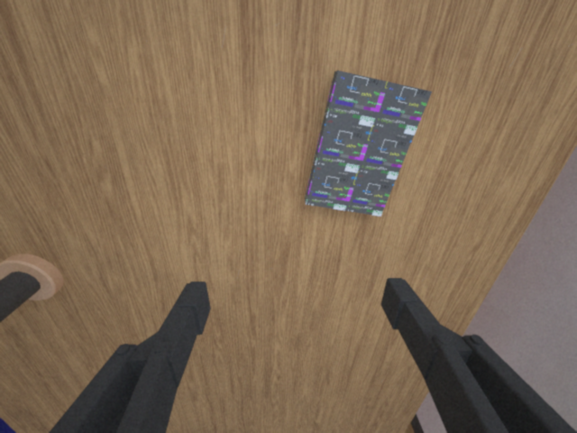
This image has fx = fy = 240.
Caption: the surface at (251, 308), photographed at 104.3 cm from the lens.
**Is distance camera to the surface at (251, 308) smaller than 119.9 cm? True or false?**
True.

